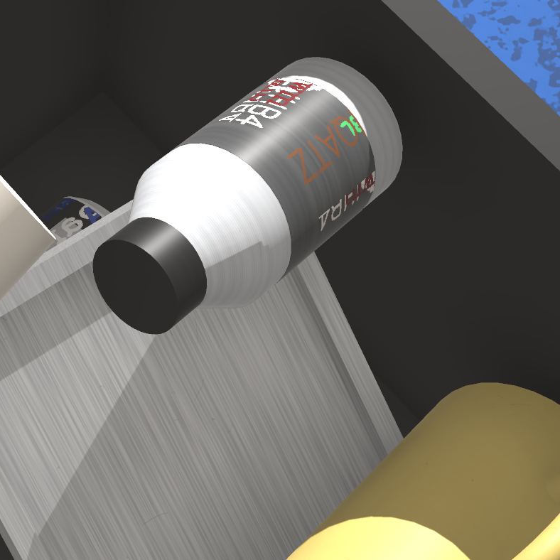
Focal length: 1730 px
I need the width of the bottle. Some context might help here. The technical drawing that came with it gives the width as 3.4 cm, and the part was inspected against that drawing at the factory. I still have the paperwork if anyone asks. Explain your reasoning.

Real size = 3.4 cm (as stated)
There's nothing to calculate: the width is 3.4 cm.
